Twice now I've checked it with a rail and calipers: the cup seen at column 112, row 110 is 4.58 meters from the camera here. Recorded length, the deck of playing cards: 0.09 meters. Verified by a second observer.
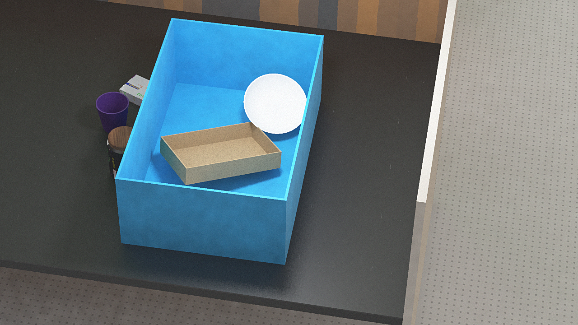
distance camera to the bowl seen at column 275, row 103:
4.56 meters
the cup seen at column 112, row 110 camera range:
4.58 meters
